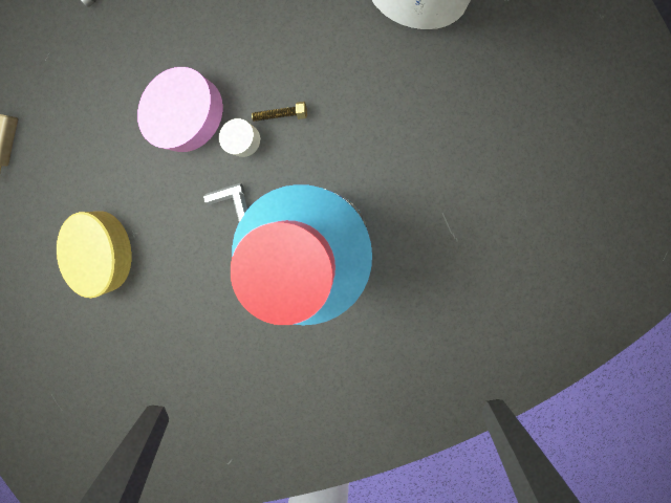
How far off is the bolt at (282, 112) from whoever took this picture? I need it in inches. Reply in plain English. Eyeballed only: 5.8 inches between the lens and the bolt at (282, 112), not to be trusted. Maybe 7.7 inches.
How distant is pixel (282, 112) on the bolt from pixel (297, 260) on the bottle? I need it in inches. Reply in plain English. About 5.1 inches.
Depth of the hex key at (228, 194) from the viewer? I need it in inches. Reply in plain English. I'd say 8 inches.
